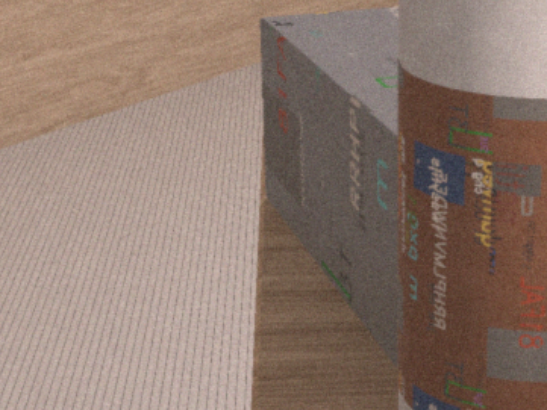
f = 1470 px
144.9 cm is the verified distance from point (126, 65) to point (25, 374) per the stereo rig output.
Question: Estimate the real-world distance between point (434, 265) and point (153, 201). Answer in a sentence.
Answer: I get 269.5 cm.

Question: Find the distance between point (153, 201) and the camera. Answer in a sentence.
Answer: It's 298.2 cm away.

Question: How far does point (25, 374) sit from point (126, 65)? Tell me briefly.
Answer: From what you told me, 144.9 cm.

